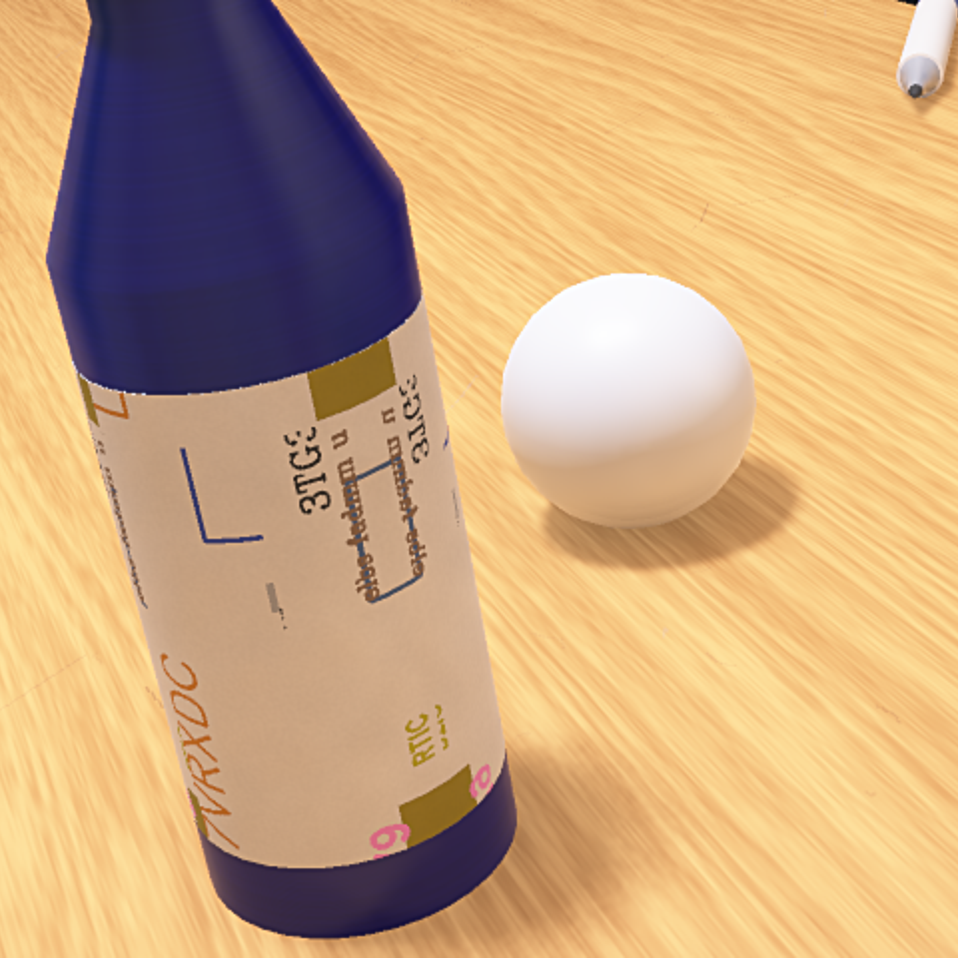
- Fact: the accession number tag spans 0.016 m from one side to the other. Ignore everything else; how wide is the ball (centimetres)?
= 5.5
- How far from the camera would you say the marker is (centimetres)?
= 70.7
